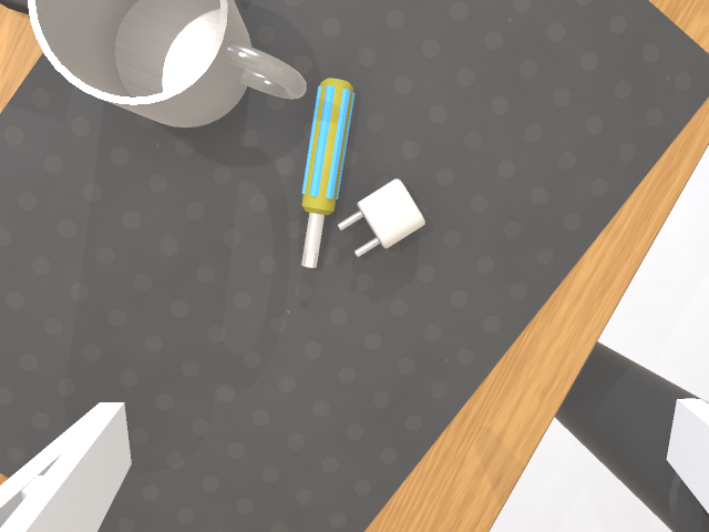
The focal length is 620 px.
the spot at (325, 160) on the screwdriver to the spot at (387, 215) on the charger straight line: 4.8 cm.
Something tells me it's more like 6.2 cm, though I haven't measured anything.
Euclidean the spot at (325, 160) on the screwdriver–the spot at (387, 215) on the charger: 4.8 cm.
